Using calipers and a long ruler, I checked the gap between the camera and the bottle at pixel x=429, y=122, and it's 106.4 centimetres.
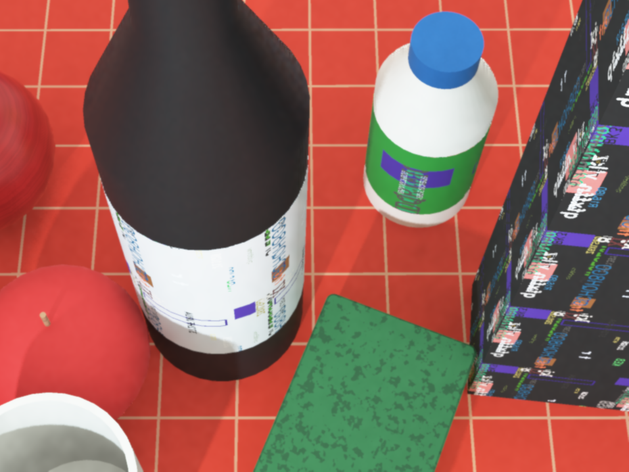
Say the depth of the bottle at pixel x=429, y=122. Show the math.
Depth ≈ 106.4 cm (your figure)
There's nothing to calculate: the depth is 106.4 cm.
